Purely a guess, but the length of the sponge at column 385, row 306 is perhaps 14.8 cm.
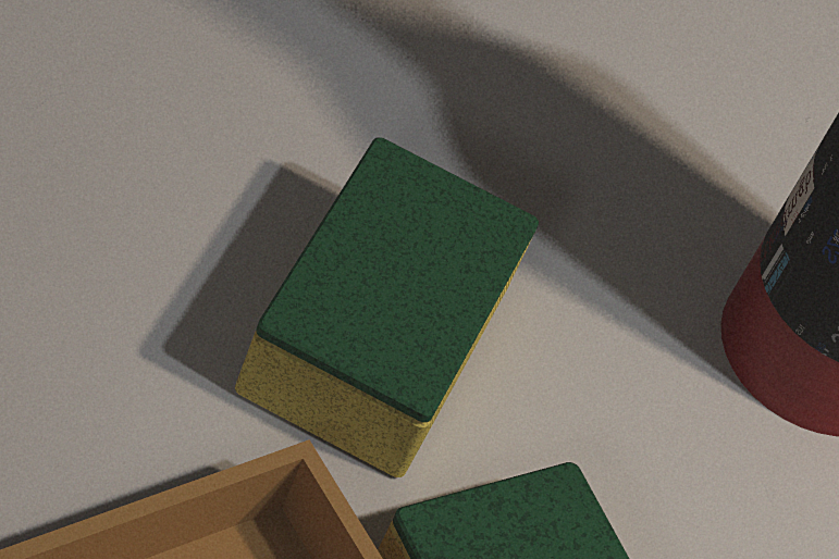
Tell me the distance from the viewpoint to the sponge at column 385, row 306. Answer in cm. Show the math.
Real size ≈ 10.6 cm
Edge pixels: (312, 433), (454, 175)
Apparent size = sqrt((454 - 312)^2 + (433 - 175)^2) = 294 px
Focal length ≈ 2690 px
Depth = focal length * real size / apparent size = 2690 * 10.6 / 294 = 97.0 cm
